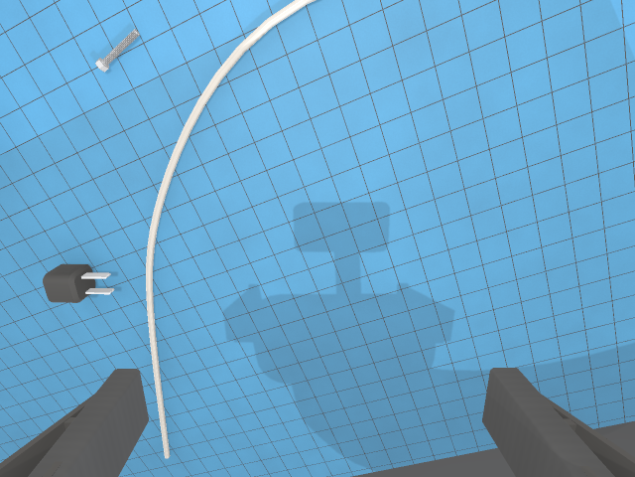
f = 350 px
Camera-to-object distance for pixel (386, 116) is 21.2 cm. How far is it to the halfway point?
10.6 cm
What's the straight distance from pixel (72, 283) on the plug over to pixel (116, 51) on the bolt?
15.5 cm
